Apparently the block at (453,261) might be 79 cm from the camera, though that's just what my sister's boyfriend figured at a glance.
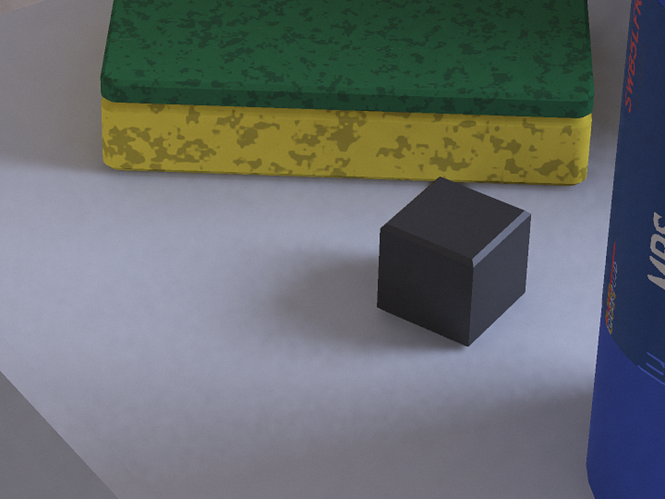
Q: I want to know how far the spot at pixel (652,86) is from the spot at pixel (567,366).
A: about 10.9 cm
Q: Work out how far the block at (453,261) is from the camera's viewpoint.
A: about 58.2 cm
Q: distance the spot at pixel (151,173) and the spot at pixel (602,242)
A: about 10.1 cm
